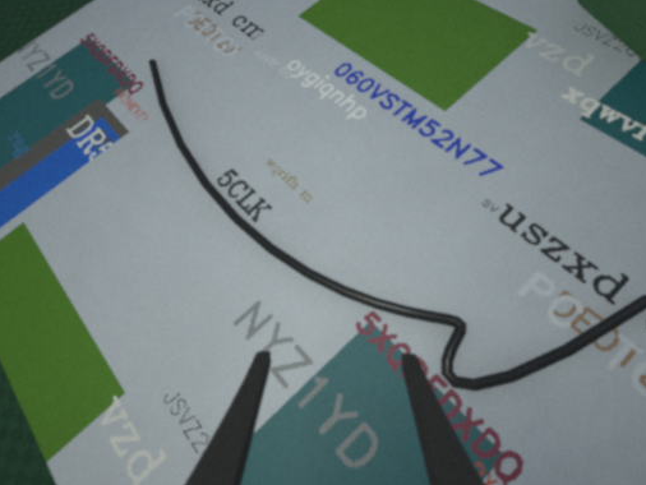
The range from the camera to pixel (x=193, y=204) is 29 cm.
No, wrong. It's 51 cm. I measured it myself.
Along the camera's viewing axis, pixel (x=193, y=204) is 51 cm out.
